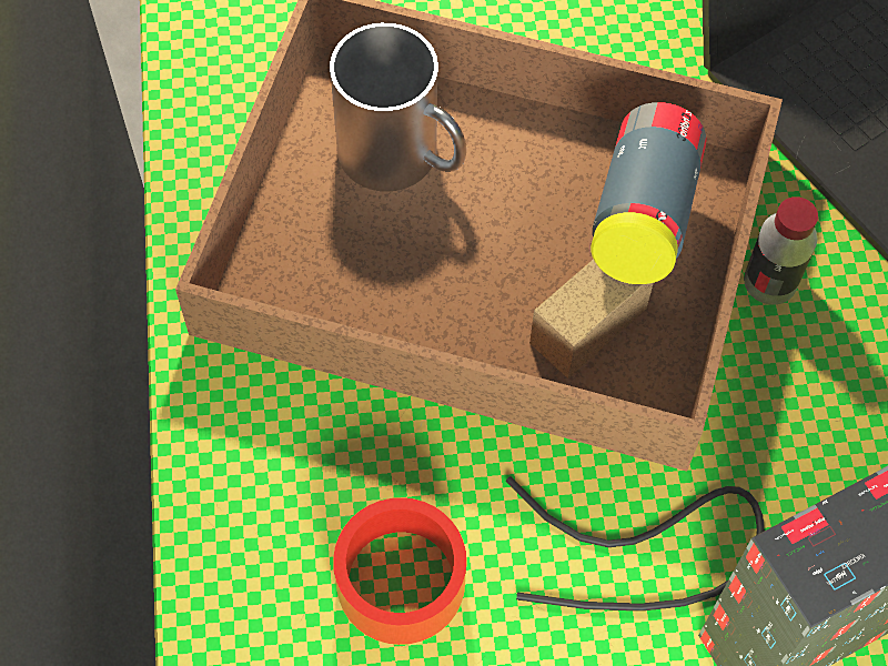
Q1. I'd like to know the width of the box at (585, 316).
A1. 8.5 centimeters

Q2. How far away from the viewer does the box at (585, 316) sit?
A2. 118.2 centimeters

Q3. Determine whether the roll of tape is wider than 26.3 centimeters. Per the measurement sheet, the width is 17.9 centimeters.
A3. no

